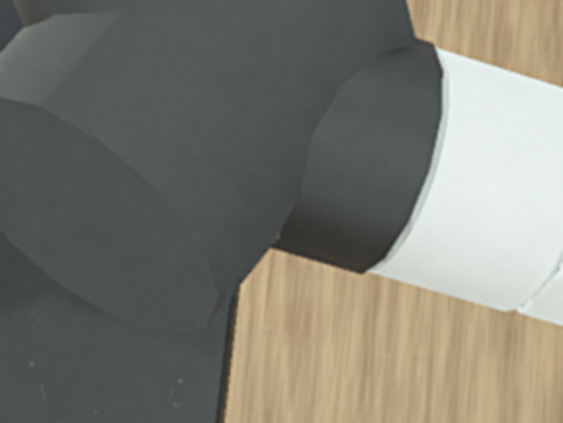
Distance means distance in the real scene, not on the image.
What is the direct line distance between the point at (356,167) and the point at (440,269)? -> 50 mm.
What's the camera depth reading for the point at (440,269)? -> 996 mm.
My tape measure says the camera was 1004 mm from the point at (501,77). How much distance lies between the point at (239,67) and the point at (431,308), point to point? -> 1274 mm.
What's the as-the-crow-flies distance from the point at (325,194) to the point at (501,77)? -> 75 mm.
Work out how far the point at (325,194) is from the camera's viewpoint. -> 970 mm.
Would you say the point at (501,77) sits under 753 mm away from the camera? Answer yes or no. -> No.
